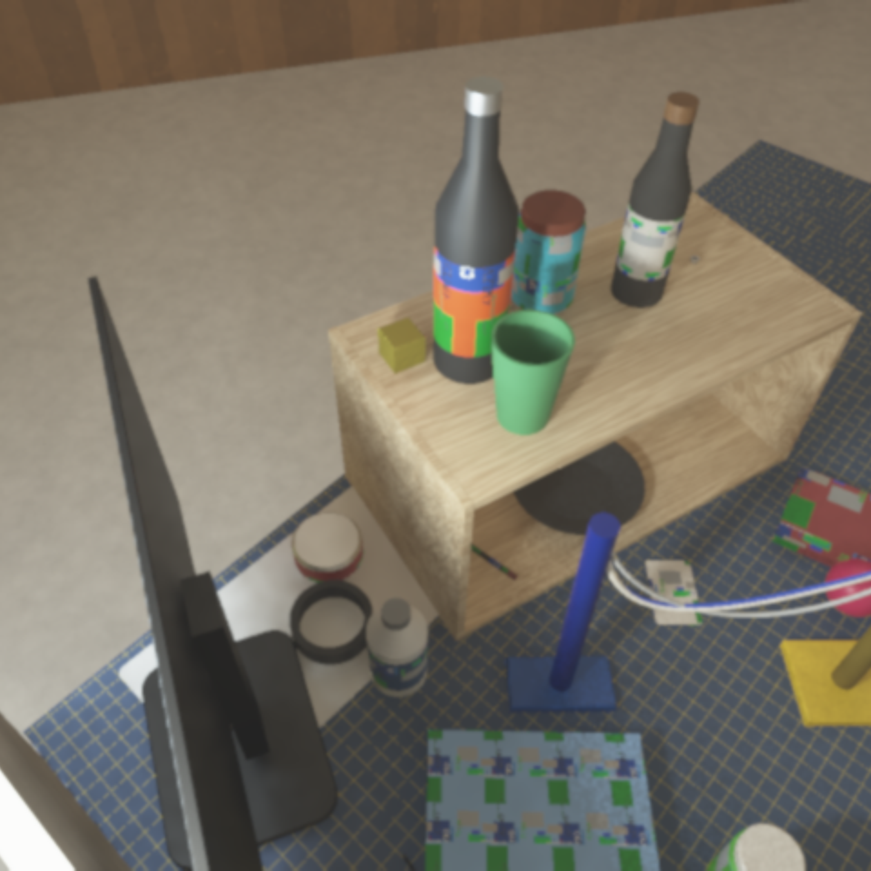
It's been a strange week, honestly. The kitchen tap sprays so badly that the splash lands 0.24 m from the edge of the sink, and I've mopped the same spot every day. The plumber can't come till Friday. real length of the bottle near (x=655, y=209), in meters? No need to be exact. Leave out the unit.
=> 0.23
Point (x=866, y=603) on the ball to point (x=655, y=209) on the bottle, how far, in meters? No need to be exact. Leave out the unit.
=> 0.5
